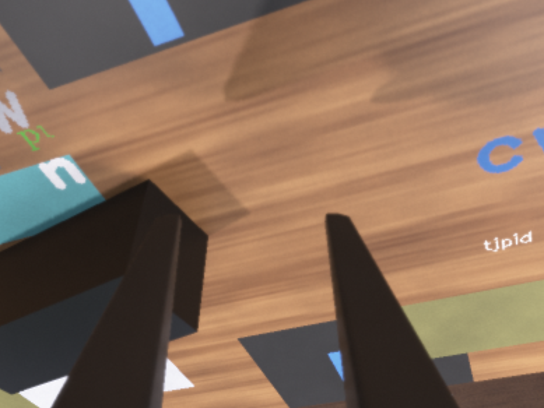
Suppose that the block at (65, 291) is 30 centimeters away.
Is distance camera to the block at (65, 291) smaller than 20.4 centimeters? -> No.
